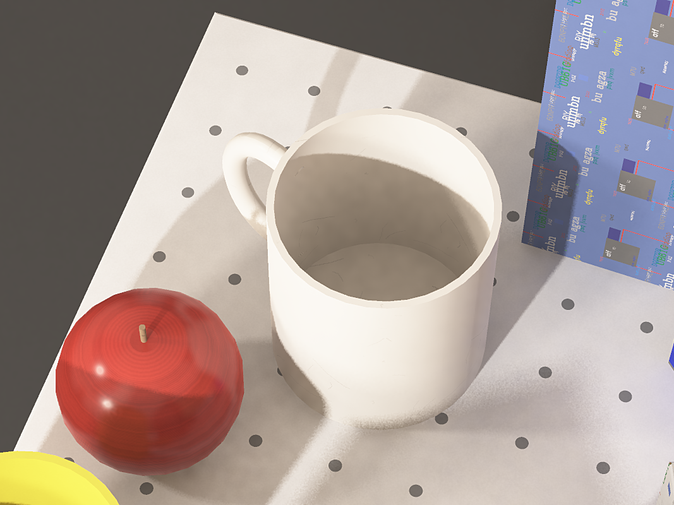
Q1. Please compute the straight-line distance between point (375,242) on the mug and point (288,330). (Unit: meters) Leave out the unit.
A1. 0.089

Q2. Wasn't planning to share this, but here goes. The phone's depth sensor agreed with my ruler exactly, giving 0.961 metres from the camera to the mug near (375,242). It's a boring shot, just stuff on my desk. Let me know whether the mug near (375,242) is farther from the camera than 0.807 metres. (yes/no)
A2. yes

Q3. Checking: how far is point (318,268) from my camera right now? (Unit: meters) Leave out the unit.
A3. 0.955

